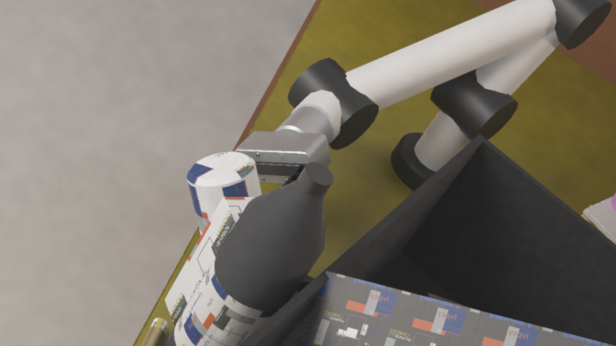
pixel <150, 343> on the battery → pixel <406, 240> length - 16.7 inches
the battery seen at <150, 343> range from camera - 47.7 inches
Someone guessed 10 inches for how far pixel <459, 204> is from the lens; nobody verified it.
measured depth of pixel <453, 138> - 63.5 inches
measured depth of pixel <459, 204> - 57.5 inches
